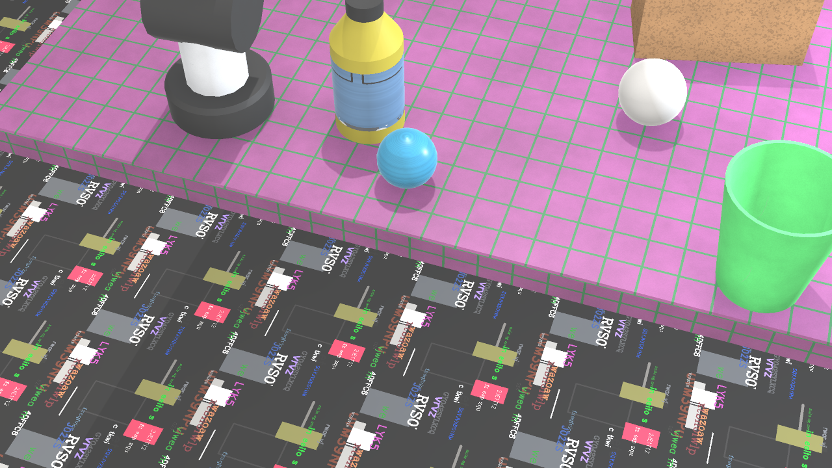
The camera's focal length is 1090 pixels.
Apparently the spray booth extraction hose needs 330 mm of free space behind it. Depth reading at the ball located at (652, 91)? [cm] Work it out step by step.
Actual size ≈ 5.5 cm
Edge pixels: (628, 116), (676, 68)
Apparent size = √((676 − 628)² + (116 − 68)²) = 68 px
Distance from the camera = focal length × actual size ÷ apparent size = 1090 × 5.5 ÷ 68 = 88.2 cm
